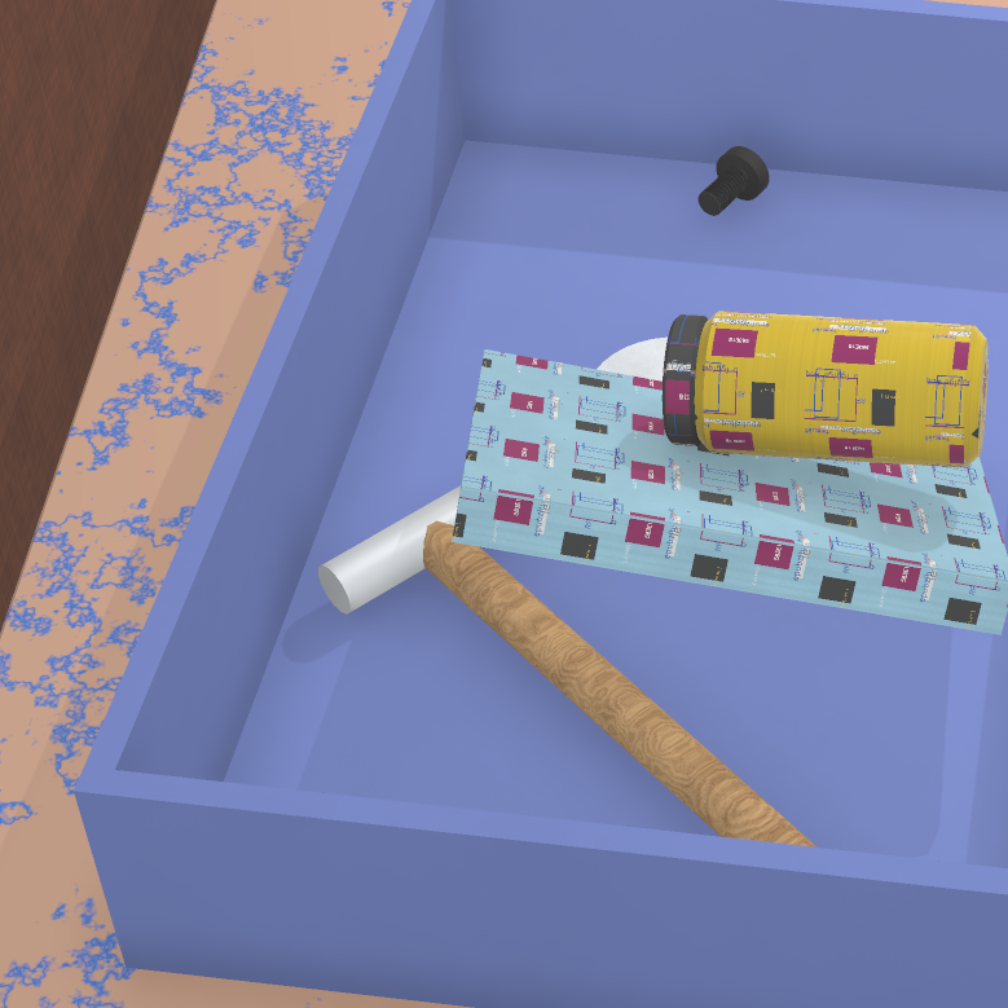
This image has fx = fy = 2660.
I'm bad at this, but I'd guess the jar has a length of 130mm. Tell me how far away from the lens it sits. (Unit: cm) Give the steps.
Real span ≈ 14.9 cm
Opposite edges: (662, 378), (986, 397)
Apparent span = √((986 − 662)² + (397 − 378)²) = 325 px
Distance from the camera = focal length × real span / apparent span = 2660 × 14.9 / 325 = 122.0 cm
